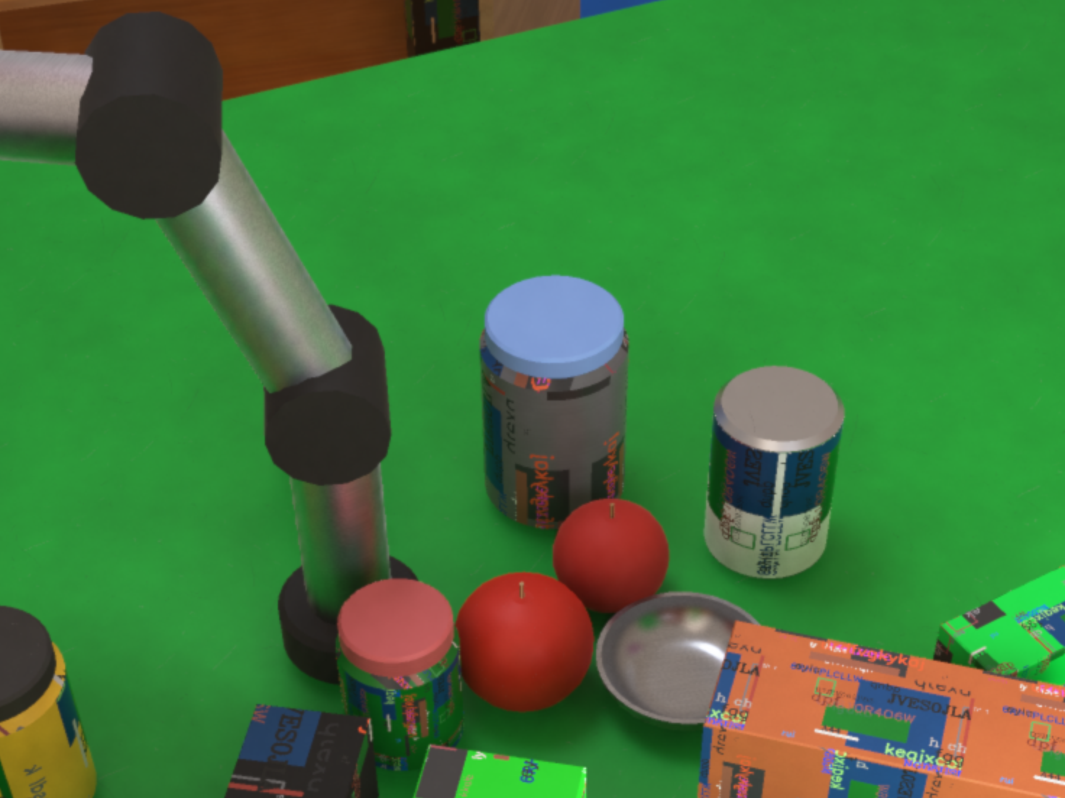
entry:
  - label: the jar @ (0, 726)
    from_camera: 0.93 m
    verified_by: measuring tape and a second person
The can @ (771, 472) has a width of 0.07 m.
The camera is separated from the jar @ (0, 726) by 0.93 m.
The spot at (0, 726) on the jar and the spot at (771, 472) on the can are 0.43 m apart.
